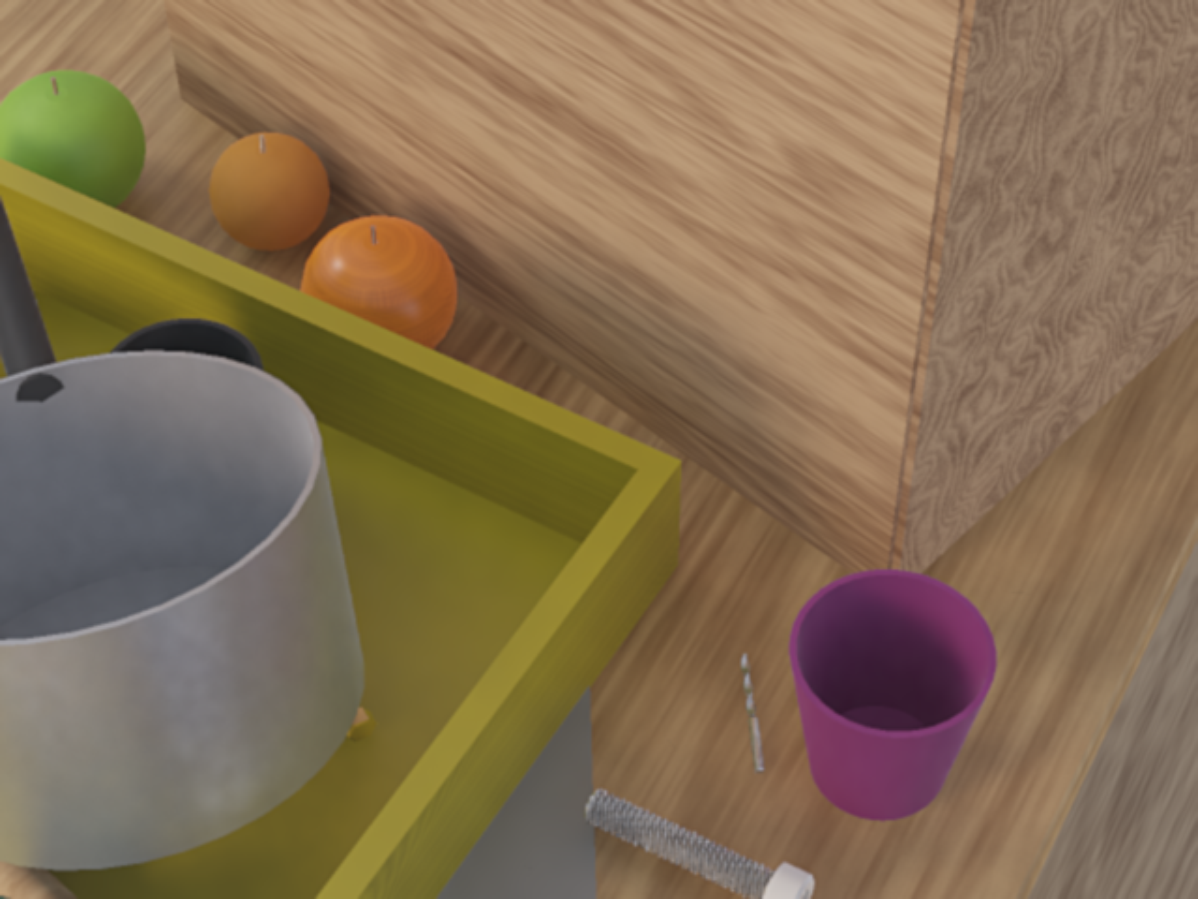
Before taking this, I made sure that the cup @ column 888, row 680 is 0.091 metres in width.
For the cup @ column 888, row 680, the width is 0.091 metres.
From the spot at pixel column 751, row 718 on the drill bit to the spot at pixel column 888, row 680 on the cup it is 0.073 metres.
